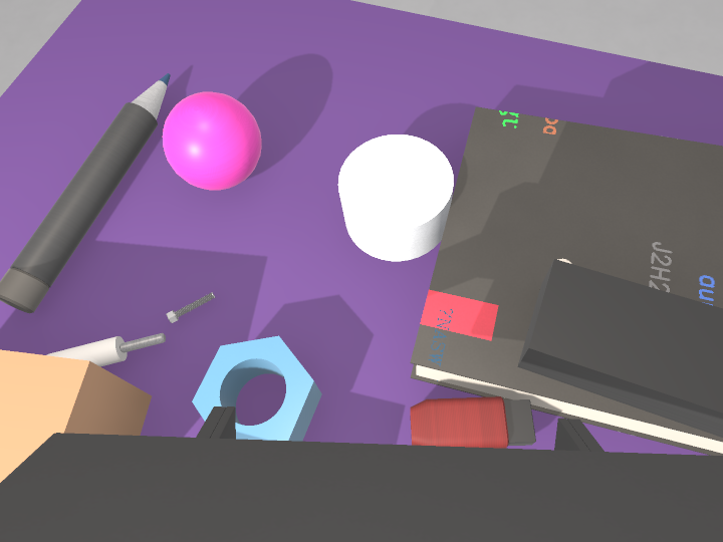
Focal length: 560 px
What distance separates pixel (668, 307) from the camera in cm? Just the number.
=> 17.9
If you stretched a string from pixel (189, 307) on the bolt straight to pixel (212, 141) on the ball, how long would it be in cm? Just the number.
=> 7
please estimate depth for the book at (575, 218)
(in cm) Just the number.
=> 22
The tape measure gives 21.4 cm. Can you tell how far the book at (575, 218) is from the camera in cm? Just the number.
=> 21.4
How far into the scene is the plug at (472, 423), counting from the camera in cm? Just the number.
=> 18.7
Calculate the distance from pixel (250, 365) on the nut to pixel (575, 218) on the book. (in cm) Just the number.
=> 13.5
